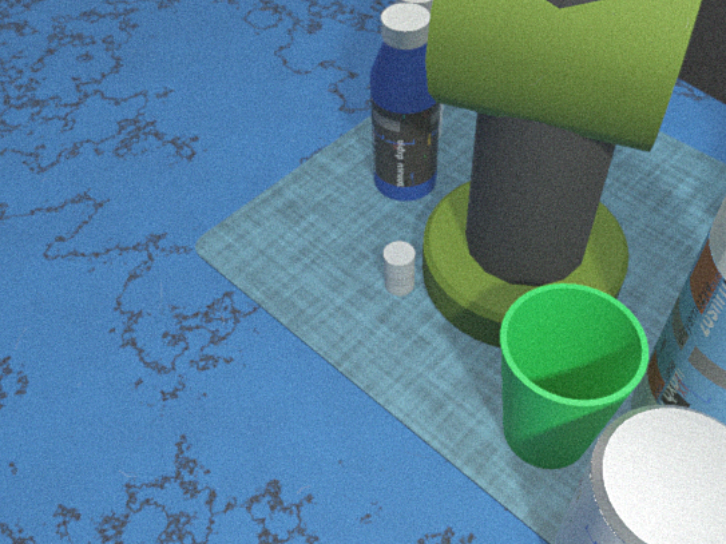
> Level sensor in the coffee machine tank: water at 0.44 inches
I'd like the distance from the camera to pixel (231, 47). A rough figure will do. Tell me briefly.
The distance from the camera to pixel (231, 47) is 27 inches.
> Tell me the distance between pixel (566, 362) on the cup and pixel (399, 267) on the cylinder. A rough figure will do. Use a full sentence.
In the real scene, pixel (566, 362) on the cup and pixel (399, 267) on the cylinder are separated by 5 inches, point to point.
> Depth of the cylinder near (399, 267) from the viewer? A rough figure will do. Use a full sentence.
The distance from the camera to the cylinder near (399, 267) is 19 inches.
